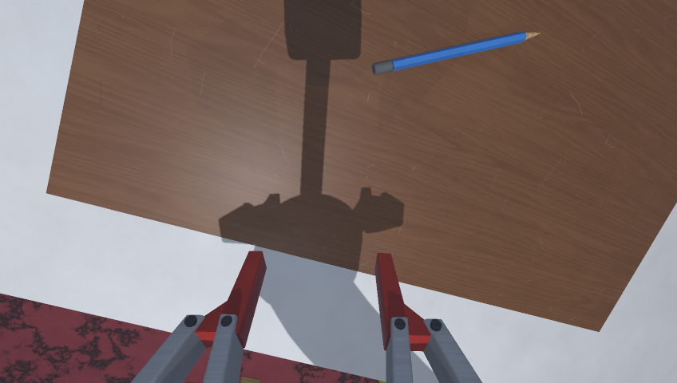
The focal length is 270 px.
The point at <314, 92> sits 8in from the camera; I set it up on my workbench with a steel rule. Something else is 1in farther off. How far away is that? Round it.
That would be 9in.
